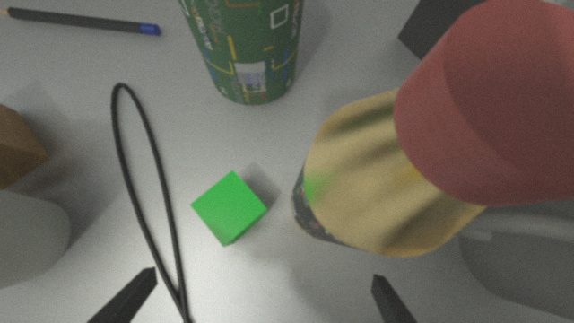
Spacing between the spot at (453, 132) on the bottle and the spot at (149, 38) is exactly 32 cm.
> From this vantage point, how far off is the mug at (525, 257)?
Measured from the camera, the mug at (525, 257) is 15 cm away.
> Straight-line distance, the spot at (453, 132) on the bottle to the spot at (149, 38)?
The spot at (453, 132) on the bottle and the spot at (149, 38) are 32 cm apart.
